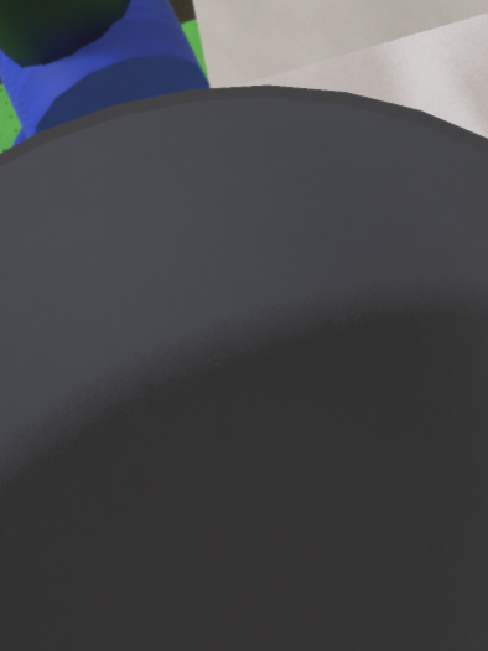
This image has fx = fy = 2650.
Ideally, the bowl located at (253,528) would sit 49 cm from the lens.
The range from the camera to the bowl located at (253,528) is 54 cm.
